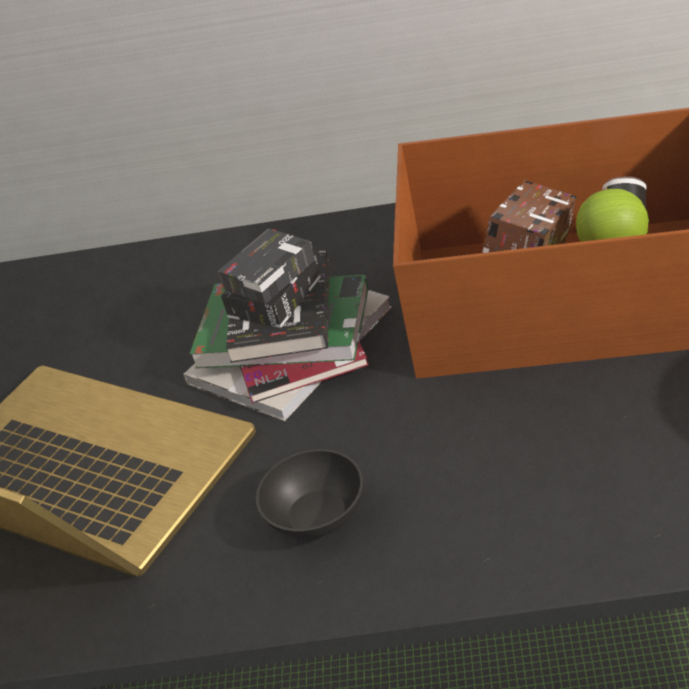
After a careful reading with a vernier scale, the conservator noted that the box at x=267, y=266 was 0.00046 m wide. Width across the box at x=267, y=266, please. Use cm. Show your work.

0.00046 m can't be right, so I'll go by the picture.
Distance ≈ 138.4 cm
Edges: (235, 293), (297, 237)
Size in the image = sqrt((297 - 235)^2 + (293 - 237)^2) = 84 px
Focal length ≈ 1160 px
Real size = distance * size in the image / focal length = 138.4 * 84 / 1160 = 10.0 cm
